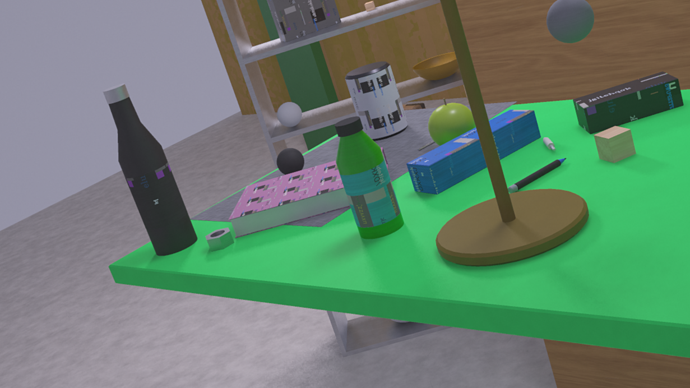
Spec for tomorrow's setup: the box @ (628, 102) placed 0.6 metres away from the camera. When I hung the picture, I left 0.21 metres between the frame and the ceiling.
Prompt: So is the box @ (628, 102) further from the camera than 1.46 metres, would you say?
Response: no

